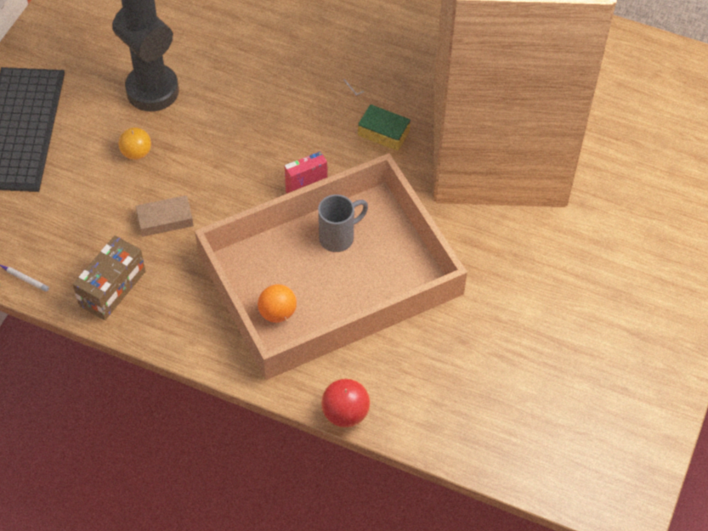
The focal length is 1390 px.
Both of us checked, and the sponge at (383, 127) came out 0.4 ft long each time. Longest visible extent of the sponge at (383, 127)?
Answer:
0.4 ft
